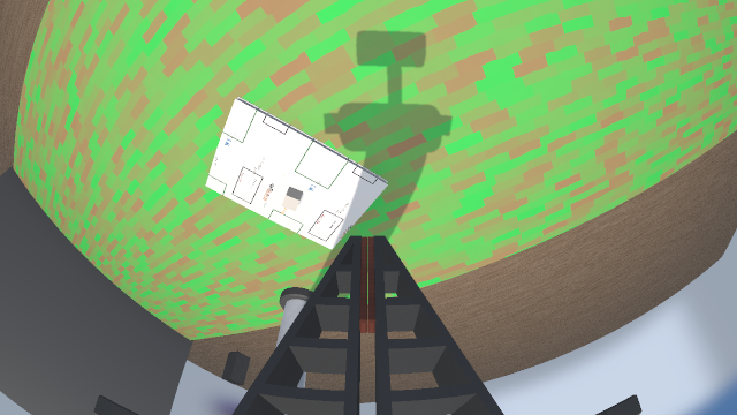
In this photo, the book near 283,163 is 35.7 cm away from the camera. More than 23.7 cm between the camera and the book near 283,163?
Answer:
yes
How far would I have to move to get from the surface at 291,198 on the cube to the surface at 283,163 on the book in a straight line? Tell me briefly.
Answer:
Straight line: 4.8 cm.
